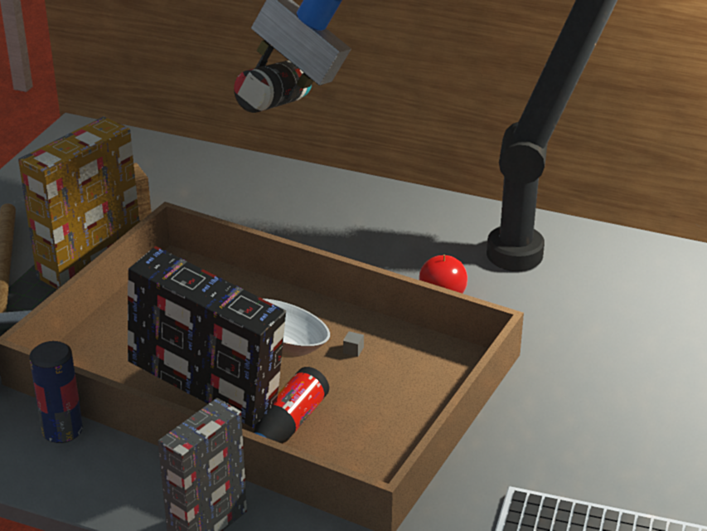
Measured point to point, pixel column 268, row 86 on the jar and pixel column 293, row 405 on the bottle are 0.48 metres apart.
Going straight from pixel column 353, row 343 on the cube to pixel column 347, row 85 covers 0.53 metres.
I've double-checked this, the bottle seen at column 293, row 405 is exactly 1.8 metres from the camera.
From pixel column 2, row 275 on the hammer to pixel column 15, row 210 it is 0.2 metres.
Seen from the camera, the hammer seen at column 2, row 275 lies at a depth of 2.08 metres.
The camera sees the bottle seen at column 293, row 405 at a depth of 1.8 metres.
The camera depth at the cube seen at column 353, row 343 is 1.95 metres.
